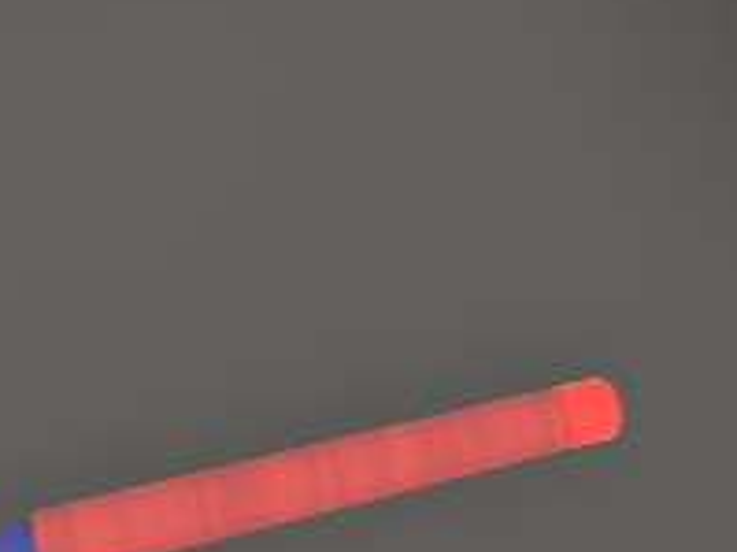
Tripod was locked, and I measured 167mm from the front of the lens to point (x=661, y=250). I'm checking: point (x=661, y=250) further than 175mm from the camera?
No.
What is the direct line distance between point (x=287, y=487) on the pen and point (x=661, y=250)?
Straight line: 58mm.
